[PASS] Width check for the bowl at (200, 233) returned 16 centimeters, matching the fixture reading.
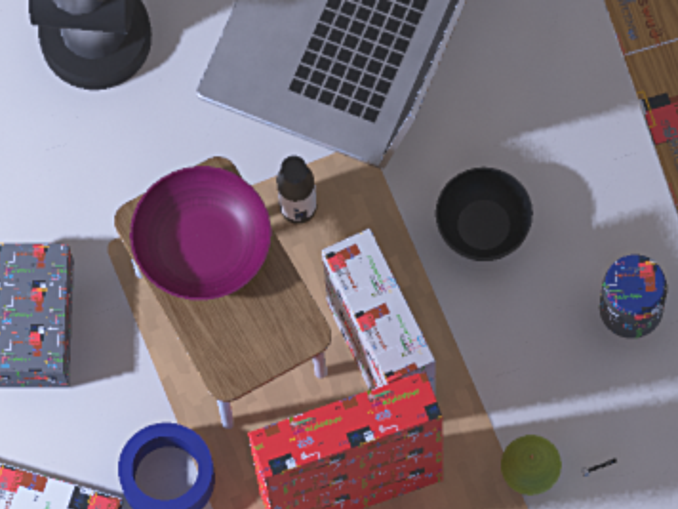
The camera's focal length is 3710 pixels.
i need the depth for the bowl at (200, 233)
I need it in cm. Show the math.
Real span ≈ 16.0 cm (as stated)
Edge pixels: (130, 233), (269, 233)
Span in the image = 269 - 130 = 139 px
Distance from the camera = focal length * real span / span in the image = 3710 * 16.0 / 139 = 427.1 cm
